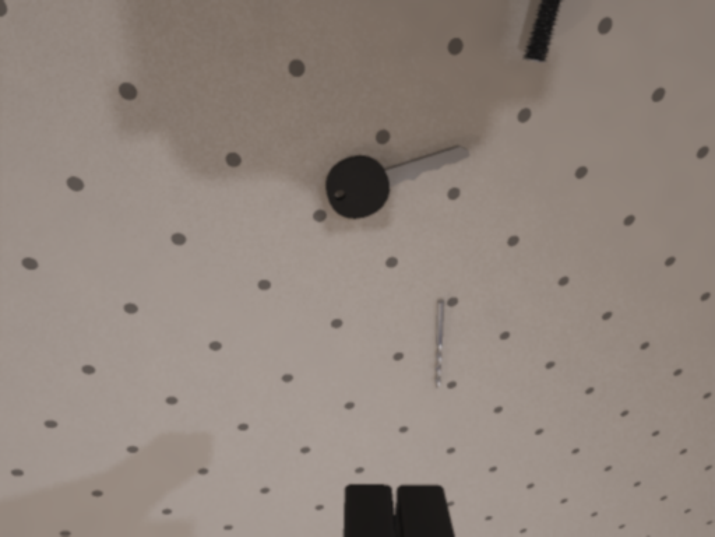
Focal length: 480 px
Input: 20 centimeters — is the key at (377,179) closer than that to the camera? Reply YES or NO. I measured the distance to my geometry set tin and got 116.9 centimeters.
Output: YES
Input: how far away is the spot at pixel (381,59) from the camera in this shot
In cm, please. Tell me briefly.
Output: I'd say 15.3 centimeters.
